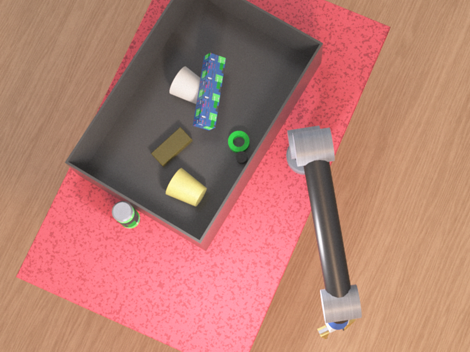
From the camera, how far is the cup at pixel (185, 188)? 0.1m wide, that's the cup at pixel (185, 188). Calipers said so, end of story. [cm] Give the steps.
Physical span = 10.0 cm (your figure)
Edge pixels: (171, 180), (202, 197)
Apparent span = sqrt((202 - 171)**2 + (197 - 180)**2) = 35 px
Focal length ~ 1020 px
Distance from the camera = focal length * physical span / apparent span = 1020 * 10.0 / 35 = 291.4 cm
